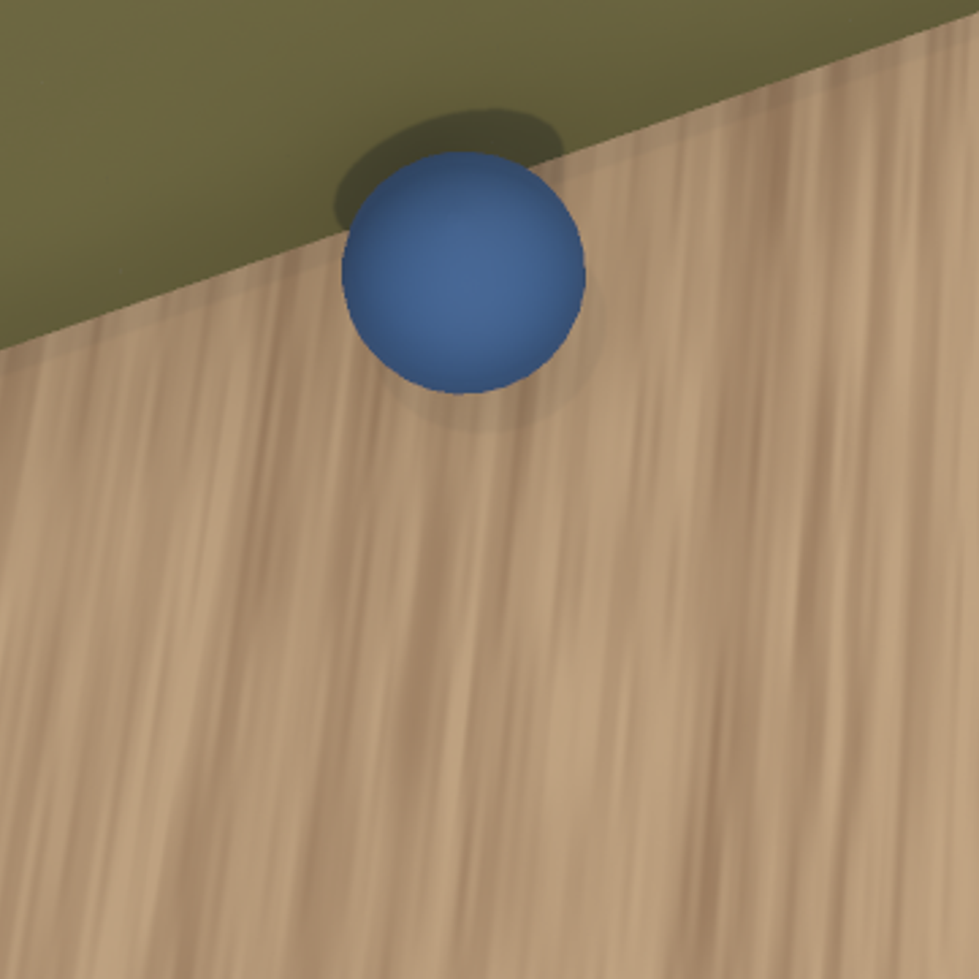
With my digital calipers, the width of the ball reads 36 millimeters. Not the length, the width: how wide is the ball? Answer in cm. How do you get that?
Actual span = 3.6 cm (from the question)
So the width is 3.6 cm.
